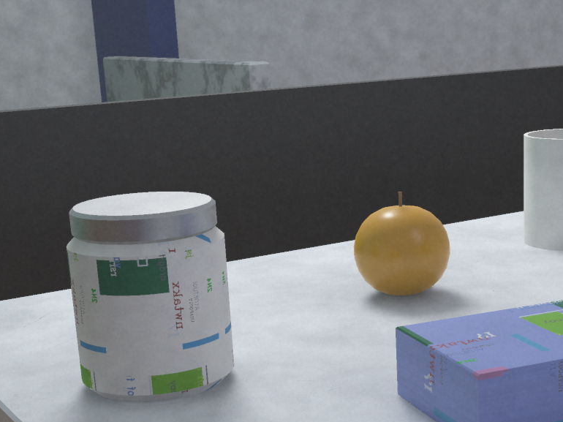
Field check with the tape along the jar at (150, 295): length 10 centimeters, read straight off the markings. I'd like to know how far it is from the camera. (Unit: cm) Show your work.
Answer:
True size ≈ 10.0 cm (from the question)
Edges: (140, 192), (159, 400)
Size in pixels = √((159 − 140)² + (400 − 192)²) = 209 px
Focal length ≈ 1080 px
Depth = focal length × true size / size in pixels = 1080 × 10.0 / 209 = 51.7 cm
